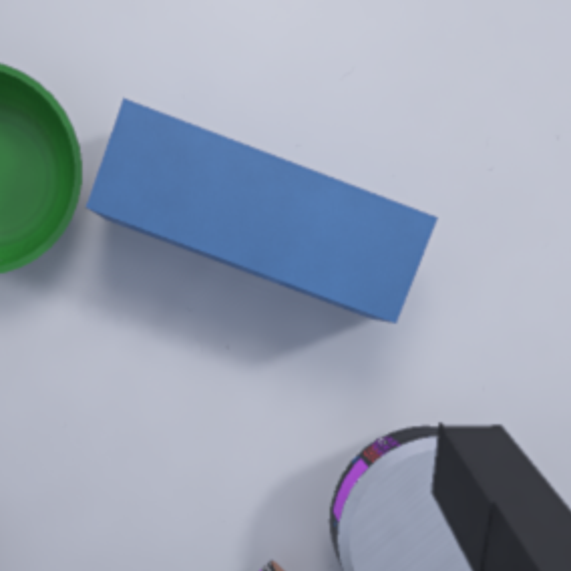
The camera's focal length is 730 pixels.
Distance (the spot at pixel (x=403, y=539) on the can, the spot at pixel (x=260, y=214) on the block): 0.142 meters.
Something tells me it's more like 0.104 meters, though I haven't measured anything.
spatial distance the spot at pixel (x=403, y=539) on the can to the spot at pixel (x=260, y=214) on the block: 0.142 meters.
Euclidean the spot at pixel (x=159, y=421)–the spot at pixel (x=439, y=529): 0.127 meters.
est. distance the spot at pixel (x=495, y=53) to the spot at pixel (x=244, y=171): 0.129 meters.
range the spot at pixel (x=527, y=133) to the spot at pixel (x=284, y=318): 0.13 meters.
